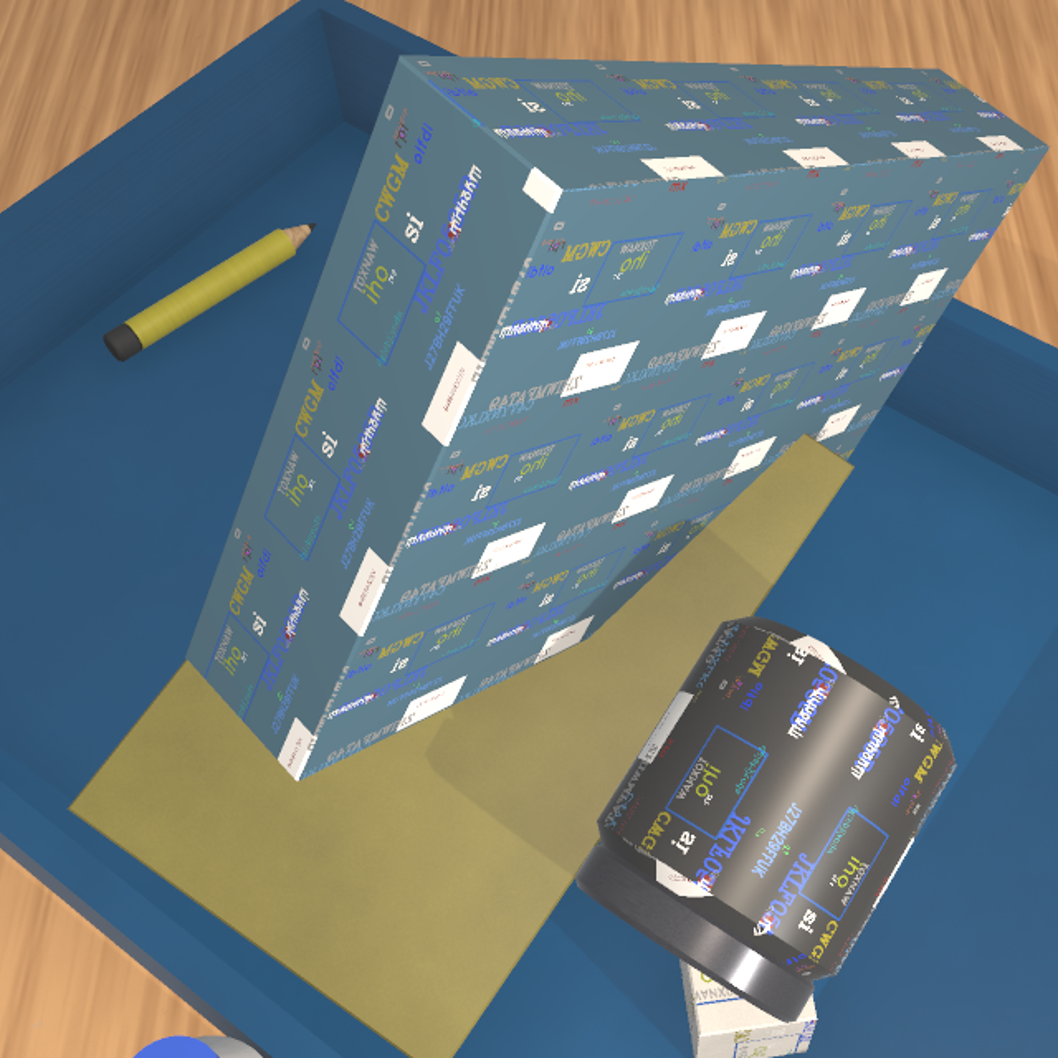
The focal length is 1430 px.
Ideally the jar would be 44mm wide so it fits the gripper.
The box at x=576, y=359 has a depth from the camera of 349mm.
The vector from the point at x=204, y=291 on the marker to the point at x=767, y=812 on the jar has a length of 428mm.
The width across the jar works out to 84mm.
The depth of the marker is 695mm.
